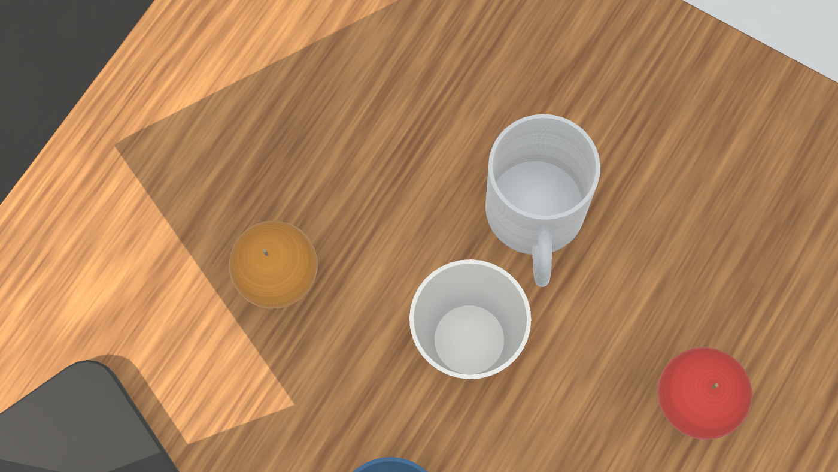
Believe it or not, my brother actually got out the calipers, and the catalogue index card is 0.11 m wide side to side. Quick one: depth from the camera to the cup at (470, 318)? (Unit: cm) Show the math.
Physical size ≈ 8.4 cm
Edges: (409, 319), (530, 319)
Apparent size = 530 - 409 = 121 px
Focal length ≈ 1130 px
Distance from the camera = focal length · physical size / apparent size = 1130 · 8.4 / 121 = 78.4 cm
